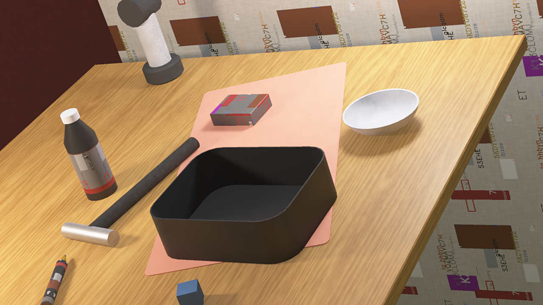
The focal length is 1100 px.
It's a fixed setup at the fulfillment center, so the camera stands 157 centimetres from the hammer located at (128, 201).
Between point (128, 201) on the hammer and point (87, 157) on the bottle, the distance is 9 centimetres.
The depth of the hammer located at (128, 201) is 157 centimetres.
